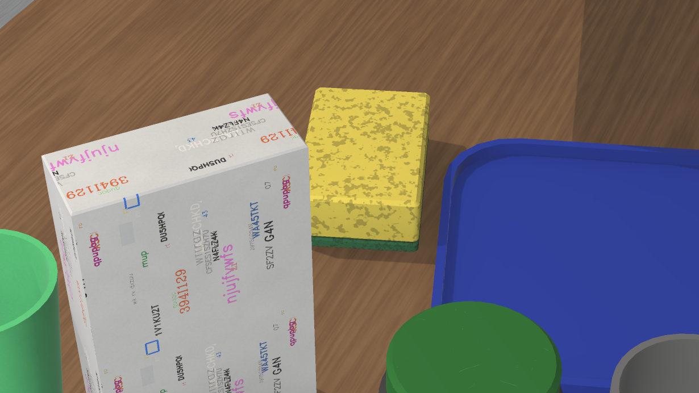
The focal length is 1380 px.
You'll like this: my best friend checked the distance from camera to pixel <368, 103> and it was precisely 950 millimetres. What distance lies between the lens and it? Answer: 950 millimetres
